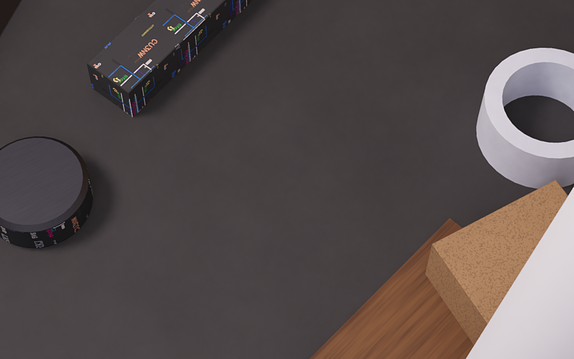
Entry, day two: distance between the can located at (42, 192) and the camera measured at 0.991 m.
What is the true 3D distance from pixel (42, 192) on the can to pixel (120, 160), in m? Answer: 0.08
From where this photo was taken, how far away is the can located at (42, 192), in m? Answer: 0.991
